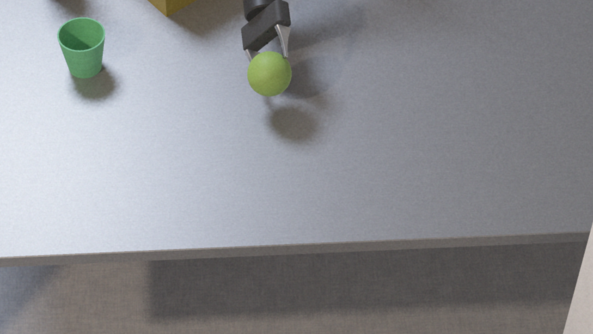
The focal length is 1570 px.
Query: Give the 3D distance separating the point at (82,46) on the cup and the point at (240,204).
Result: 48 centimeters
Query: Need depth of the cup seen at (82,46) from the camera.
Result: 300 centimeters
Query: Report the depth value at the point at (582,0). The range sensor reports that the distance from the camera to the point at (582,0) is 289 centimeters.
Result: 289 centimeters
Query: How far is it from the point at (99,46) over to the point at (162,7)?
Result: 19 centimeters
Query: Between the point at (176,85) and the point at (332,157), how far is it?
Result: 31 centimeters
